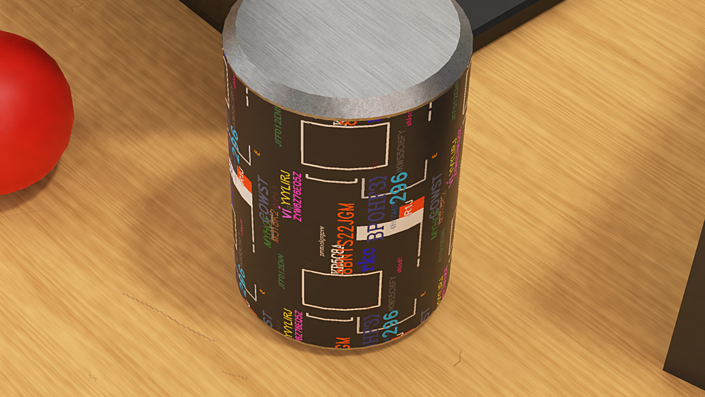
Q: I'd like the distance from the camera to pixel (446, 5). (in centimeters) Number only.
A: 42.9
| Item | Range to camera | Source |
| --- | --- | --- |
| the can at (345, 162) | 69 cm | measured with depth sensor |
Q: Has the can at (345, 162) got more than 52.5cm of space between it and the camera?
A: Yes.
